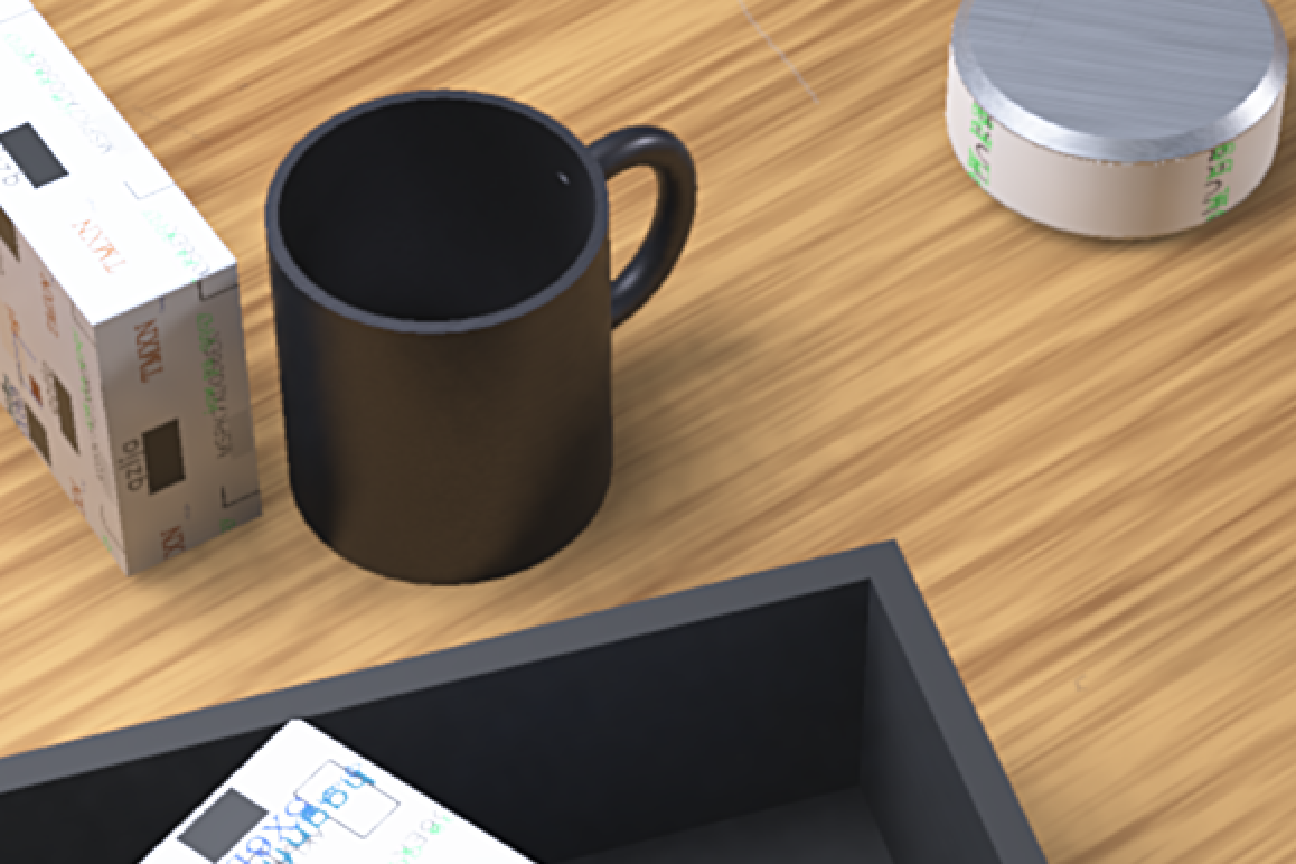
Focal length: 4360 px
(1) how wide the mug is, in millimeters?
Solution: 79 millimetres.
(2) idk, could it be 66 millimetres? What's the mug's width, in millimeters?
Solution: 79 millimetres.
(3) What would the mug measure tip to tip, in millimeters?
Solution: 115 millimetres.
